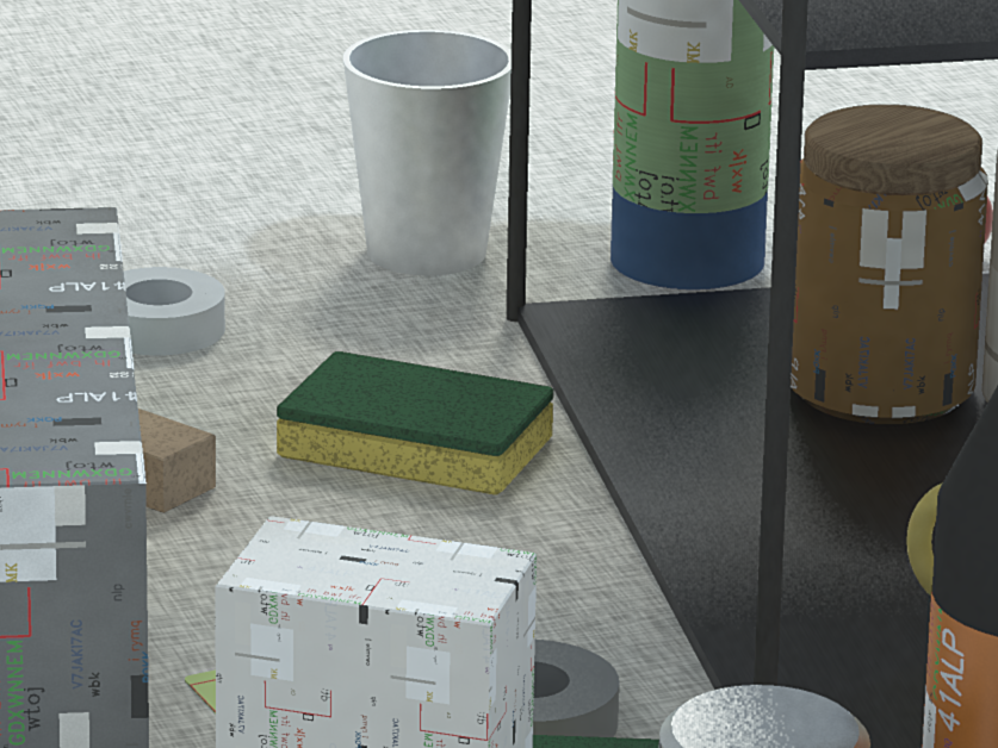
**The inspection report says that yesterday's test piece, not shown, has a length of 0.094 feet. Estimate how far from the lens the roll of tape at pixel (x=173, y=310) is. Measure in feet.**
Approx. 7.5 feet.

